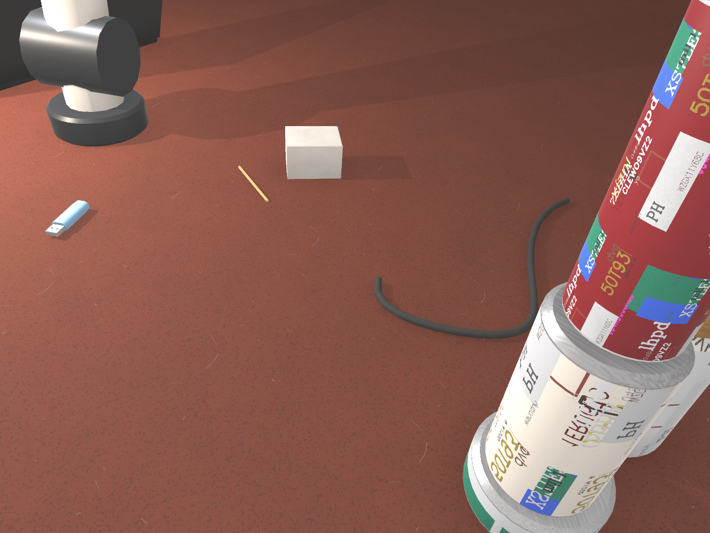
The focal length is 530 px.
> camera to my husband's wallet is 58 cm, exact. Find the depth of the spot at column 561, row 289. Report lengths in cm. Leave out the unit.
24.9
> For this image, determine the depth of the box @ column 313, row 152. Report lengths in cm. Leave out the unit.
58.9
